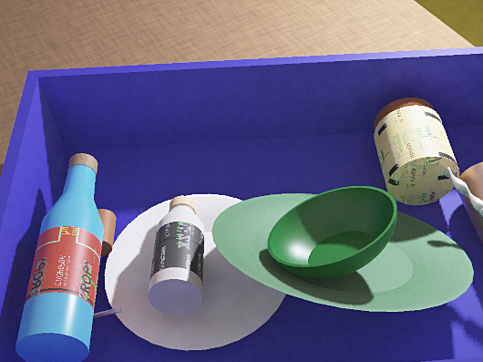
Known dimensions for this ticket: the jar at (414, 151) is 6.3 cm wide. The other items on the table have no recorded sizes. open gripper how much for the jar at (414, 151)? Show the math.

Physical size ≈ 6.3 cm (given)
Answer: 6.3 cm
